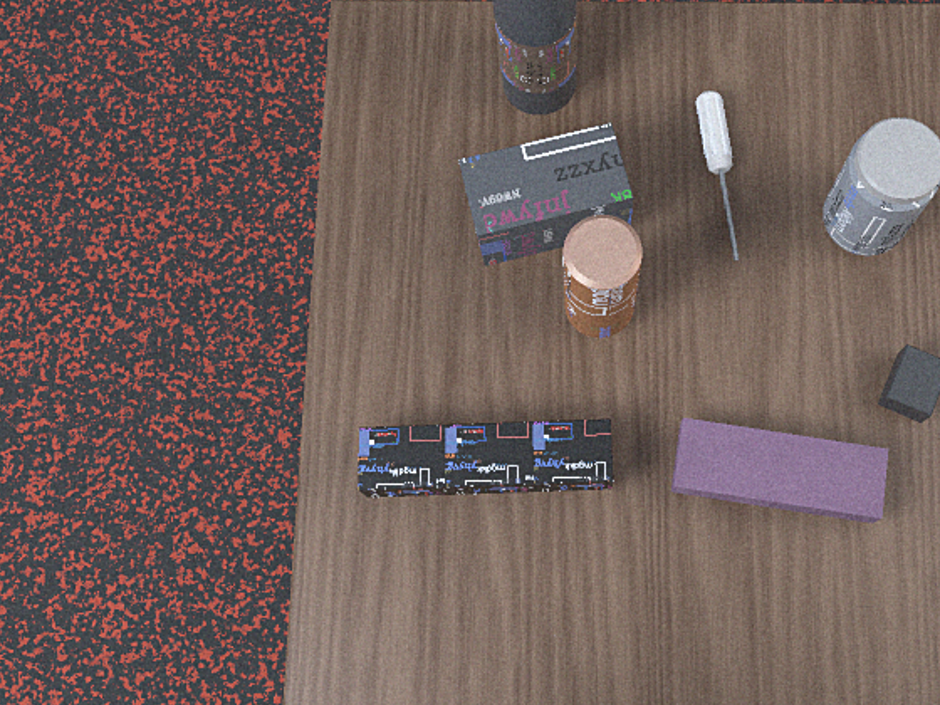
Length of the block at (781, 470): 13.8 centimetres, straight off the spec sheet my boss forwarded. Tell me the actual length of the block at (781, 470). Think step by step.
Physical span = 13.8 cm (given)
No estimate is needed, so the answer is 13.8 cm.
